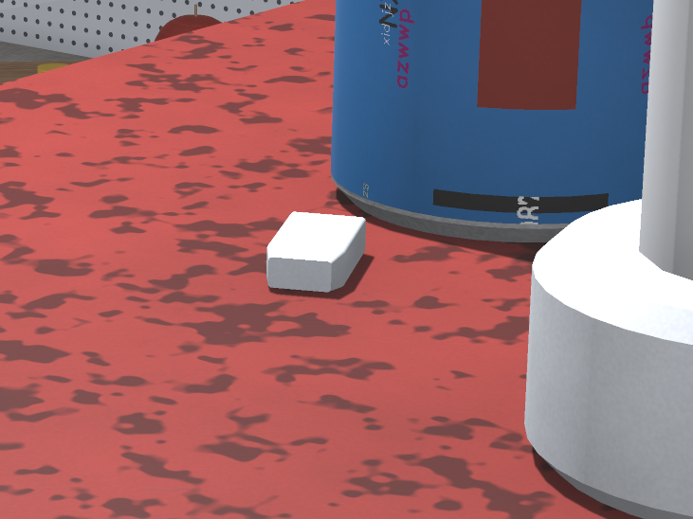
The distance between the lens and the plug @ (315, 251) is 602 millimeters.
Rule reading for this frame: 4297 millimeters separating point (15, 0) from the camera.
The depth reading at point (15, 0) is 4297 millimeters.
